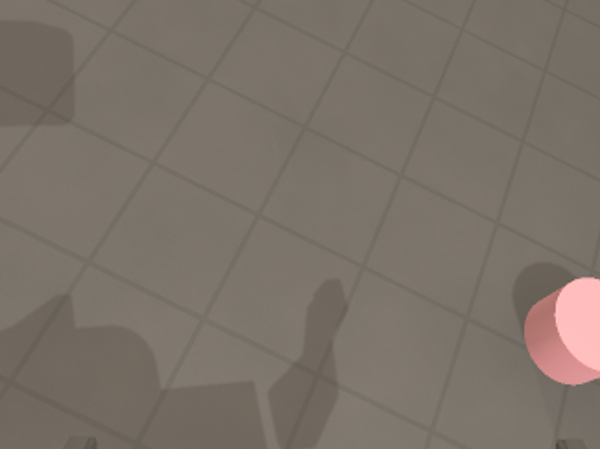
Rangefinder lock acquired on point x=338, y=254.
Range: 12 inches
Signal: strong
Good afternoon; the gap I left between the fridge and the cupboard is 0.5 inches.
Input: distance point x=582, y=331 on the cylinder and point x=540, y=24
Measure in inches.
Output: It comes to 7 inches.
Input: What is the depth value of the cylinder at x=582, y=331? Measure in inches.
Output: 11.2 inches from the camera.
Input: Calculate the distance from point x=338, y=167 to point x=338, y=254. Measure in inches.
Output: I get 1.6 inches.
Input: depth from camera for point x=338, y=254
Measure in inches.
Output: The stated value is 12 inches.
